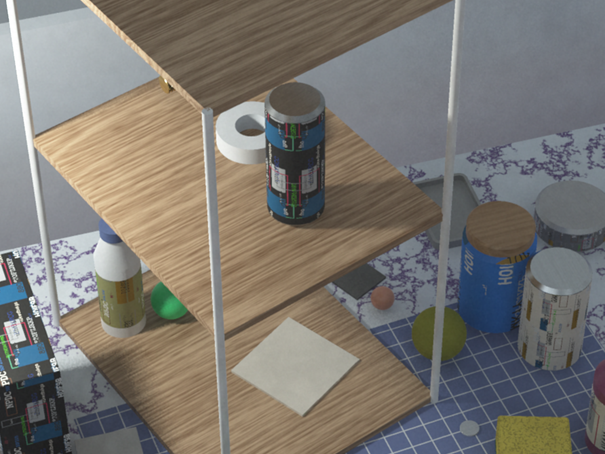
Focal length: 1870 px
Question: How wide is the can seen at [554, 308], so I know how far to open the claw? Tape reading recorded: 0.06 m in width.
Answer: No need to estimate: it's 0.06 m.

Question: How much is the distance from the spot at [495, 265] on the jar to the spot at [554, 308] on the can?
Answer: 0.07 m

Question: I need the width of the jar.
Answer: 0.06 m wide.

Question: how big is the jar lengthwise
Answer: It's 0.13 m long.

